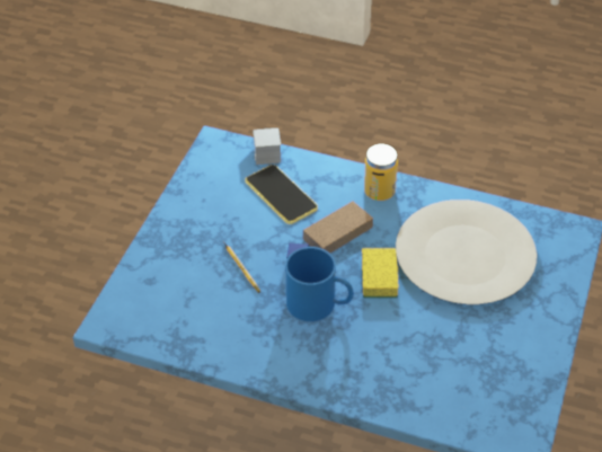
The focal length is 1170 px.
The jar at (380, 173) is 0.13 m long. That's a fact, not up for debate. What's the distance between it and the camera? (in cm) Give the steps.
Physical size ≈ 13.0 cm, as given
Edges: (381, 145), (381, 200)
Apparent size = 200 - 145 = 55 px
Depth = focal length * physical size / apparent size = 1170 * 13.0 / 55 = 276.5 cm
